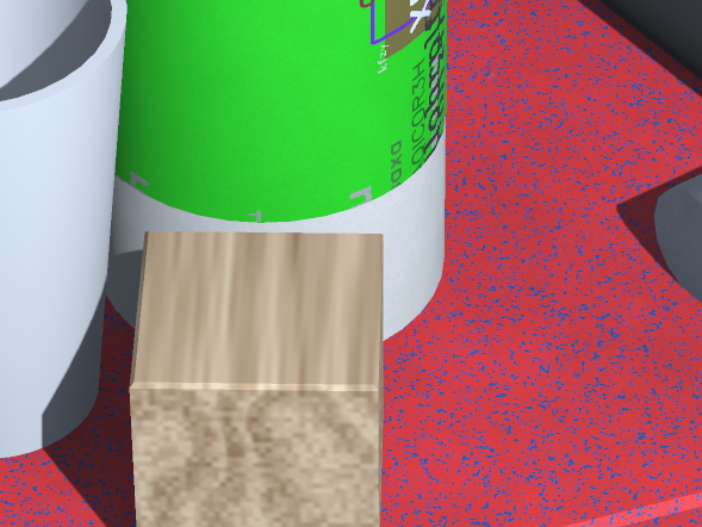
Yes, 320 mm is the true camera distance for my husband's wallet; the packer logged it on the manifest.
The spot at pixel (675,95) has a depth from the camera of 988 mm.
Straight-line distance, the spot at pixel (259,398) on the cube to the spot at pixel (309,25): 77 mm.
